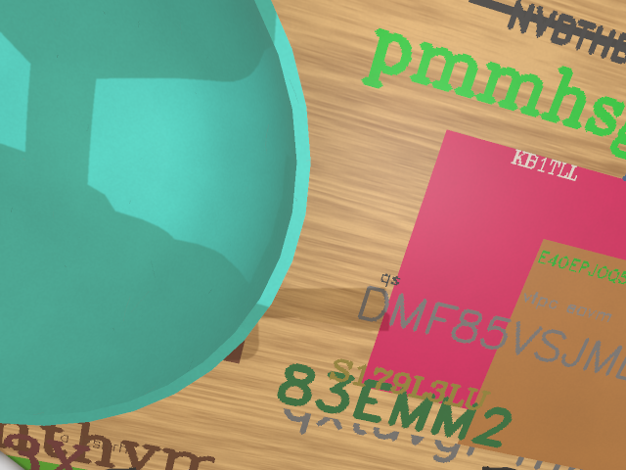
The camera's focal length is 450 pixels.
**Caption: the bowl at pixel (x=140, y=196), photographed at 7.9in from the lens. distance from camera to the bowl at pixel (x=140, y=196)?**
7.9in

